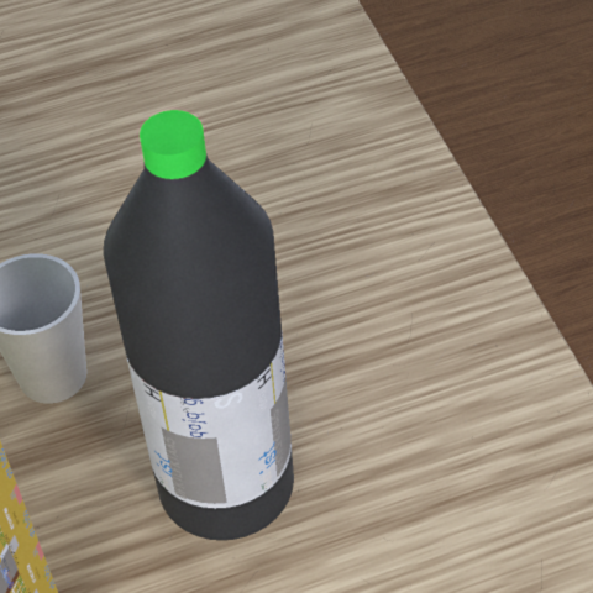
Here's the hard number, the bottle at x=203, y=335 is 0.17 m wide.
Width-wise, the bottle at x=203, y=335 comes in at 0.17 m.
